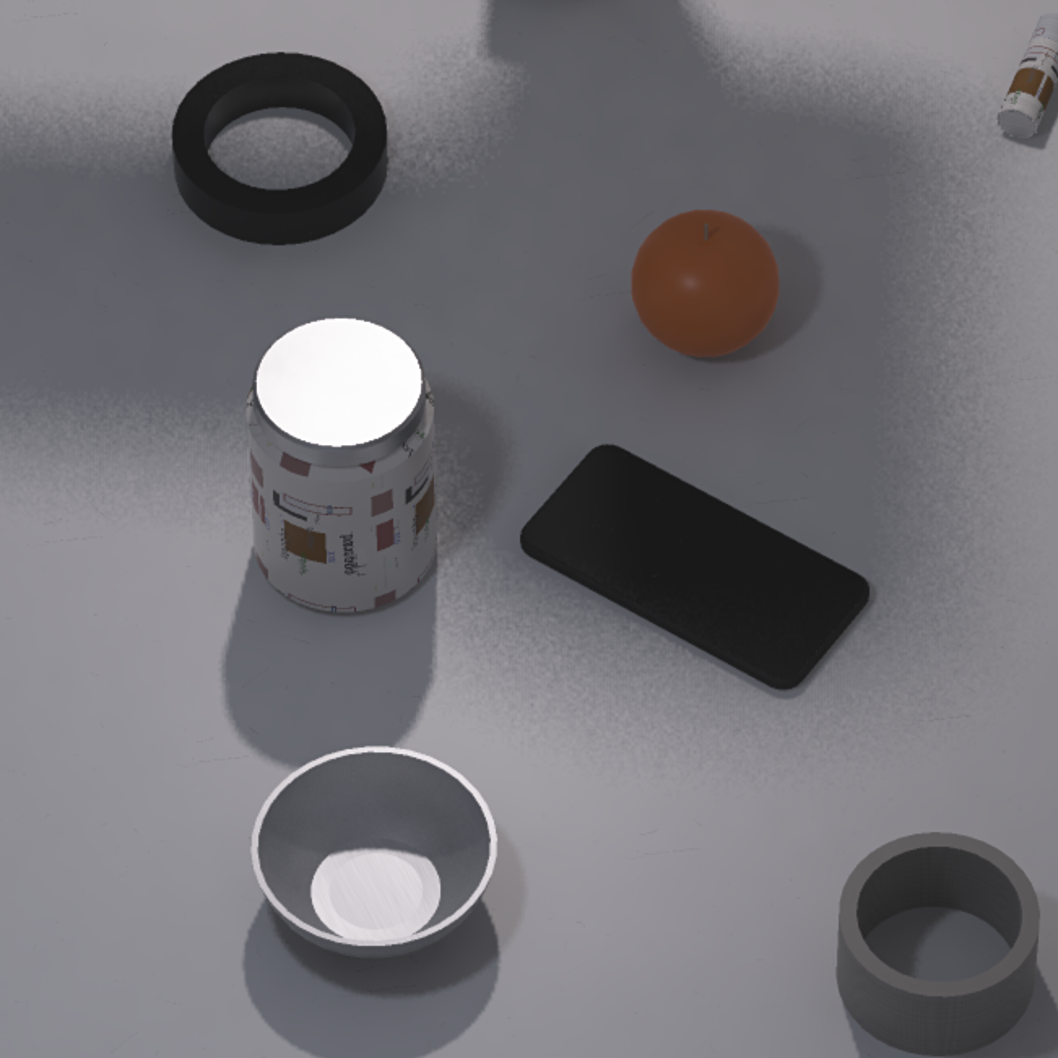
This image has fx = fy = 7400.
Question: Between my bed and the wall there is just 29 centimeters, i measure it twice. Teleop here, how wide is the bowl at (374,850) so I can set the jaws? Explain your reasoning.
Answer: Distance from the camera ≈ 343.4 cm
Edge pixels: (252, 853), (496, 853)
Size in pixels = 496 − 252 = 244 px
Actual size = distance from the camera × size in pixels / focal length = 343.4 × 244 / 7400 = 11.3 cm
